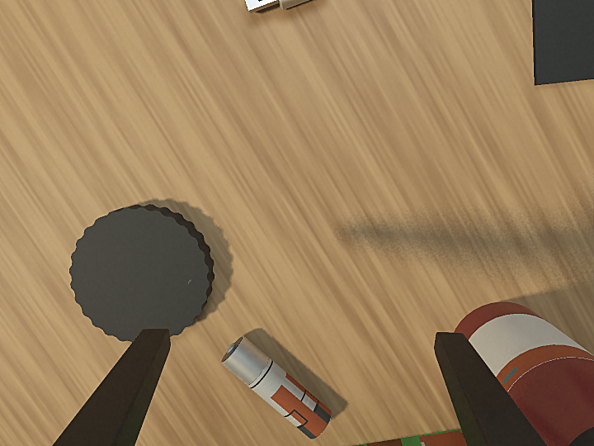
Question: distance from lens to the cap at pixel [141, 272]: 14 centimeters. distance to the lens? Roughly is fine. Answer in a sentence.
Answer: That's given as 14 centimeters.

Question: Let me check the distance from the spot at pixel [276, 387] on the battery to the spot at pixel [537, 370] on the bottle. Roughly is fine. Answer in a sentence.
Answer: It comes to 7 centimeters.

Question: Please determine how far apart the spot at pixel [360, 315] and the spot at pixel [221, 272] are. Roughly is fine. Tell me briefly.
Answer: Straight line: 4 centimeters.

